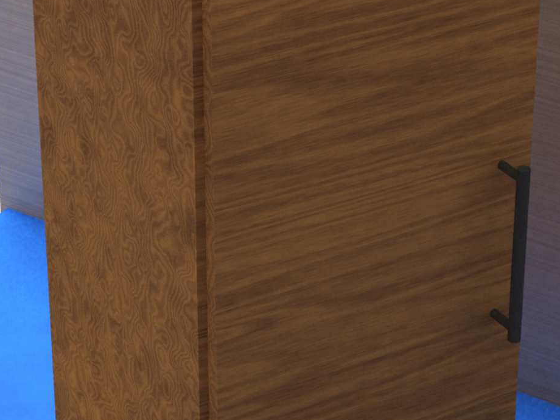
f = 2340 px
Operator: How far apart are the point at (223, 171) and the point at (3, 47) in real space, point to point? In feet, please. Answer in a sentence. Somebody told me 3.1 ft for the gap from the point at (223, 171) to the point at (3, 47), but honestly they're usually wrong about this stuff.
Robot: A straight line from the point at (223, 171) to the point at (3, 47) would be 2.8 ft long.
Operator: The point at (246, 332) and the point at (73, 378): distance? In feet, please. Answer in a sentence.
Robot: From the point at (246, 332) to the point at (73, 378) it is 1 ft.
